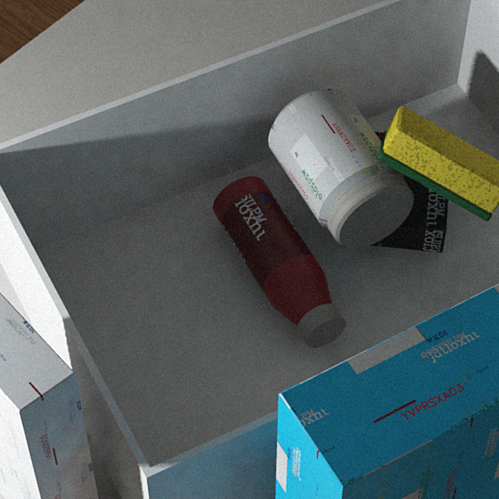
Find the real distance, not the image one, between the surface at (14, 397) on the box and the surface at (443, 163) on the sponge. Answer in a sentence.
Between the surface at (14, 397) on the box and the surface at (443, 163) on the sponge, the distance is 346 mm.
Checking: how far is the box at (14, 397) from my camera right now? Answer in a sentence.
The box at (14, 397) has a depth from the camera of 787 mm.
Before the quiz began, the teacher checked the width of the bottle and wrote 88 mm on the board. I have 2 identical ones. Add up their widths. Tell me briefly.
That comes to 176 mm.
